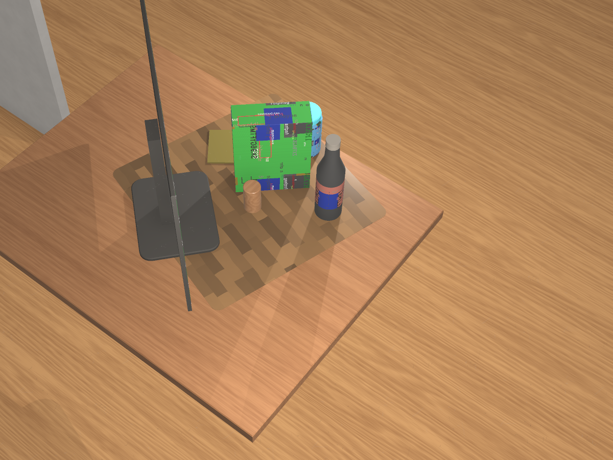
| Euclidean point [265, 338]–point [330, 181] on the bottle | 0.35 metres |
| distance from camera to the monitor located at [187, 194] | 2.02 metres |
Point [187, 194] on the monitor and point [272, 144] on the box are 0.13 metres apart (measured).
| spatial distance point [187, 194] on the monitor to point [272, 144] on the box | 0.13 metres |
